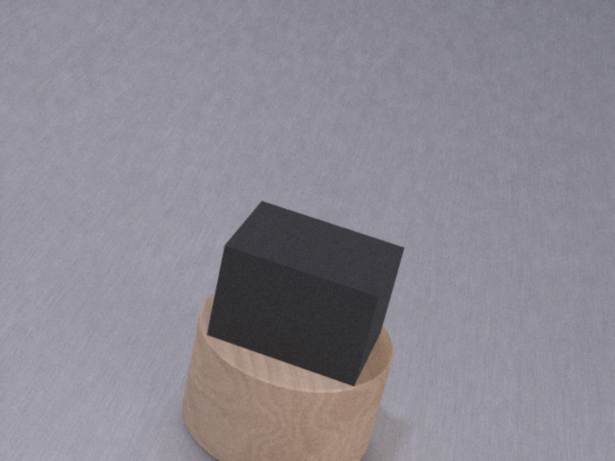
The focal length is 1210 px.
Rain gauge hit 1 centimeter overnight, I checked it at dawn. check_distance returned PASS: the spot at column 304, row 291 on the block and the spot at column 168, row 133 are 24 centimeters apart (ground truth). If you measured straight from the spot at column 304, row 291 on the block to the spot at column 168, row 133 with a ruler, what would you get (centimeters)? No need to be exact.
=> 24 centimeters
